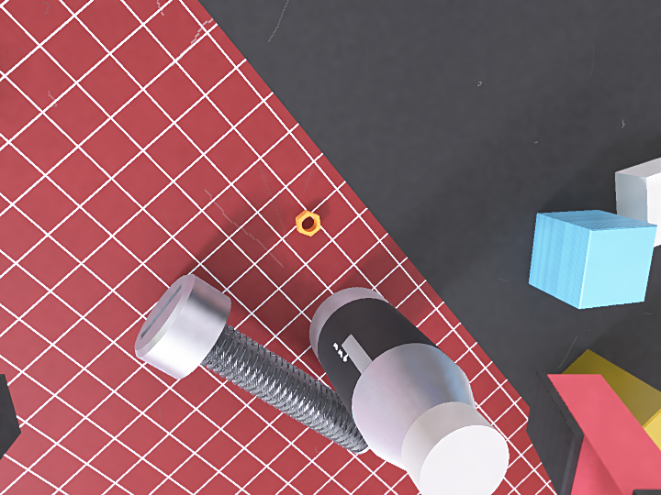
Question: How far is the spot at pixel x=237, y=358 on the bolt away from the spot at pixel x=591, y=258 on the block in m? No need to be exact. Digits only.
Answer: 0.16

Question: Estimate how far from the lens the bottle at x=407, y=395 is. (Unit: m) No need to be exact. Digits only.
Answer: 0.17

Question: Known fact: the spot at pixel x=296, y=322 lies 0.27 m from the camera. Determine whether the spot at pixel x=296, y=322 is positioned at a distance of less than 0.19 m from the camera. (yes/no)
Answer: no

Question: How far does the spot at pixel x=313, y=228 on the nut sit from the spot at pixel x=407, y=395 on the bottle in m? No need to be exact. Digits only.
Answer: 0.1

